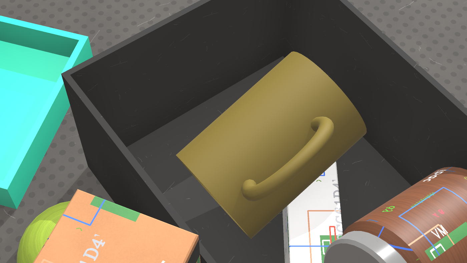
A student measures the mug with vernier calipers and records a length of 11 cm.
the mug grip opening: 7.6 cm.
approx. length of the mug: 11 cm.
